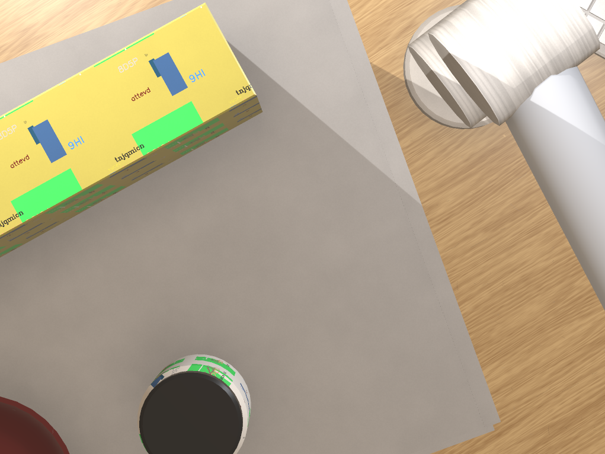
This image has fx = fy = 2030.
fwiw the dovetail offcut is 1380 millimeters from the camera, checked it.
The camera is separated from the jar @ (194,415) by 1098 millimeters.
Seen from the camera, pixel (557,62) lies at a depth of 1422 millimeters.
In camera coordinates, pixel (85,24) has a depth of 1830 millimeters.
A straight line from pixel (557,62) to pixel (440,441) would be 339 millimeters long.
